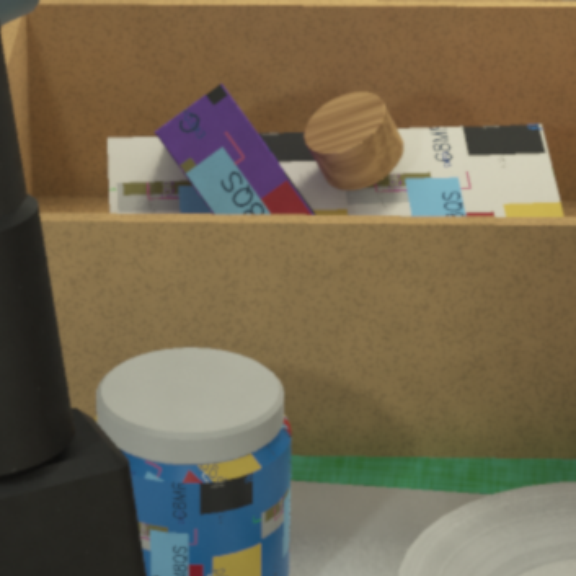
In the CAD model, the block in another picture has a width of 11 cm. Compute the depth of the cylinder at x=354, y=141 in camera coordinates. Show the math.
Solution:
Real size ≈ 4.3 cm
Edges: (315, 161), (392, 122)
Apparent size = √((392 - 315)² + (161 - 122)²) = 86 px
Focal length ≈ 2360 px
Depth = focal length × real size / apparent size = 2360 × 4.3 / 86 = 118.0 cm
